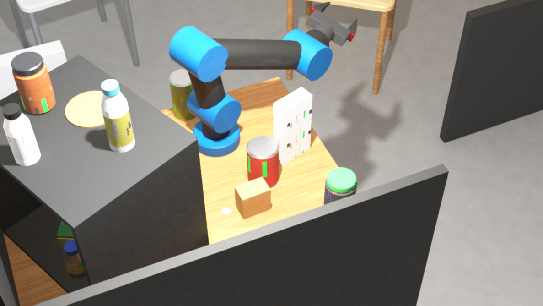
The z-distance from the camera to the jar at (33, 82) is 1.44 m.
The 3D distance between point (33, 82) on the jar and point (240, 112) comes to 0.54 m.
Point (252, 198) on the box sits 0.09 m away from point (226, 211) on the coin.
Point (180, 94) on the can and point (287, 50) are 0.31 m apart.
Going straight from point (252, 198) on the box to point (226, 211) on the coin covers 0.09 m.
